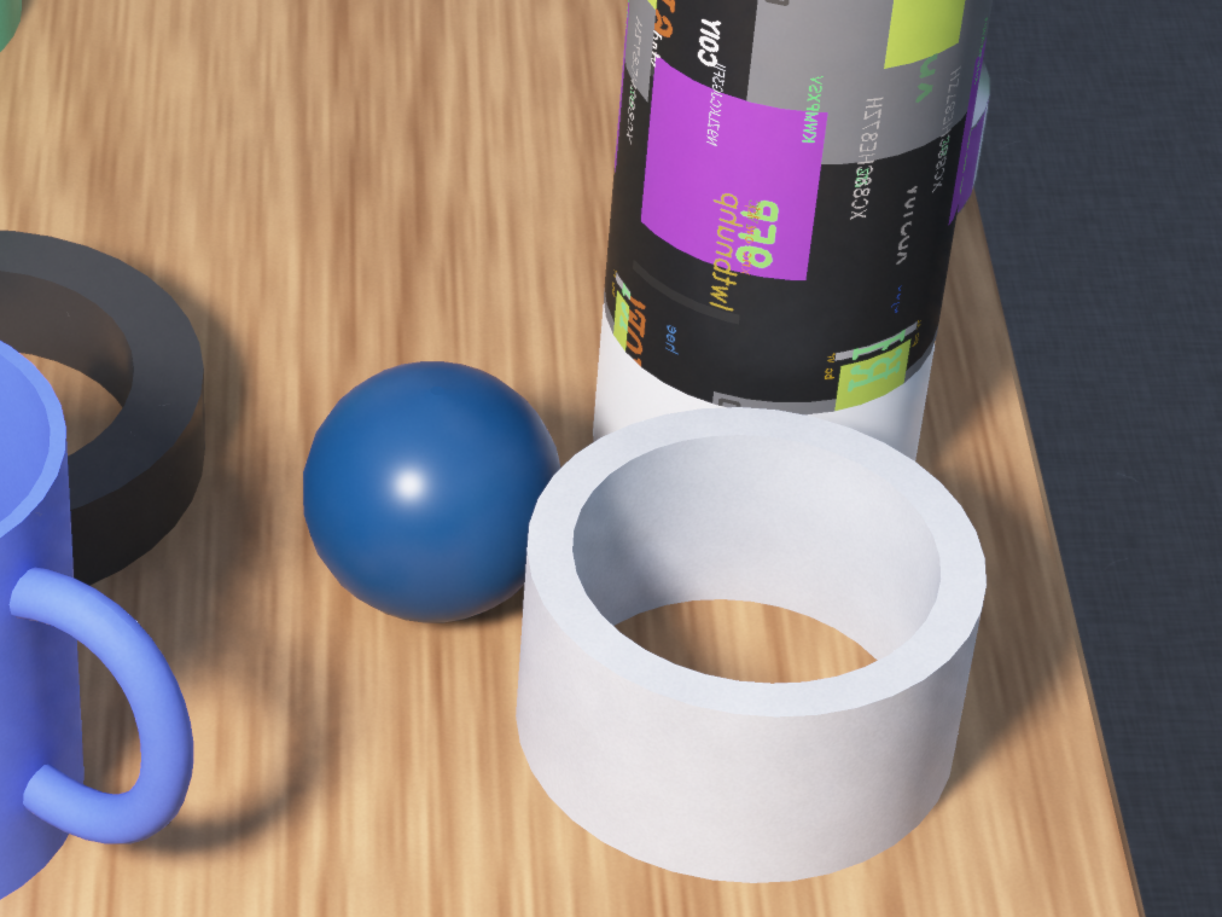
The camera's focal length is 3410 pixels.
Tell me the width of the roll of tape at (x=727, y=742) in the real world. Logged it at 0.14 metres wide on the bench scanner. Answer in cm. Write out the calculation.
Actual size = 14.0 cm (from the question)
There's nothing to calculate: the width is 14.0 cm.
